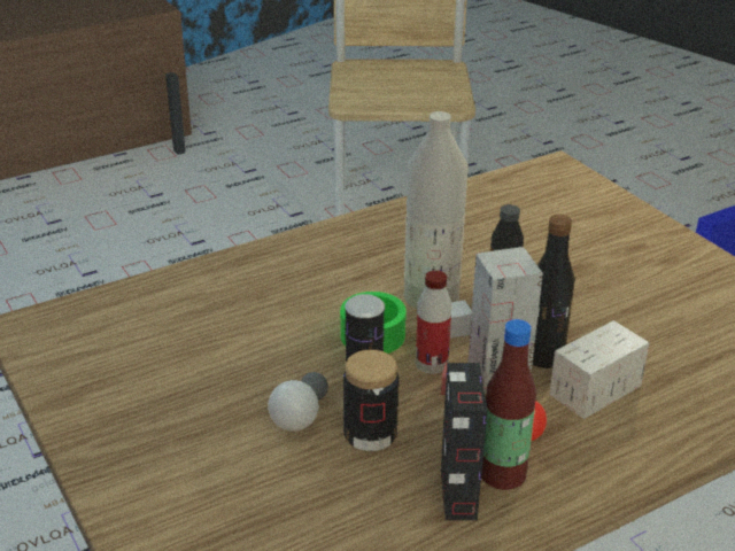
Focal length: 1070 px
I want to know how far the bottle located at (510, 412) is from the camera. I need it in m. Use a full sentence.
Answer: In camera coordinates, the bottle located at (510, 412) has a depth of 1.27 m.
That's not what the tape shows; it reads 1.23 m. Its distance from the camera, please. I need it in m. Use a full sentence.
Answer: In camera coordinates, the bottle located at (510, 412) has a depth of 1.23 m.
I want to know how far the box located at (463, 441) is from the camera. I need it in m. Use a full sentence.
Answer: The distance from the camera to the box located at (463, 441) is 1.19 m.
